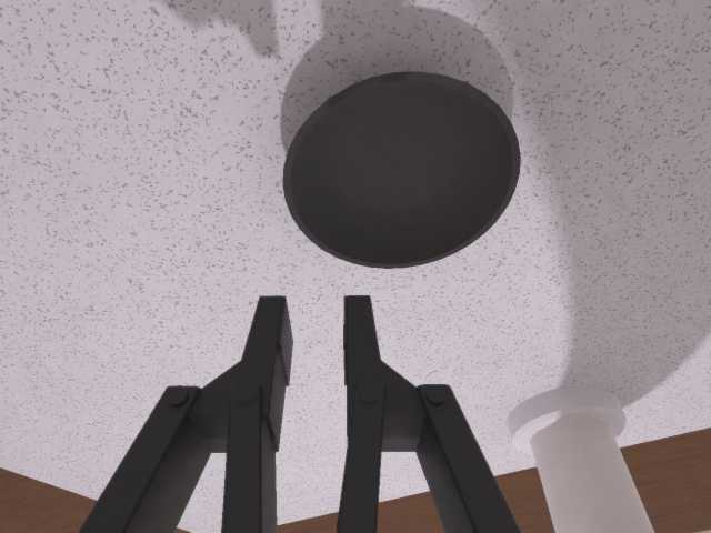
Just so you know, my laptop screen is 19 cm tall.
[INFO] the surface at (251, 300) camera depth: 28 cm
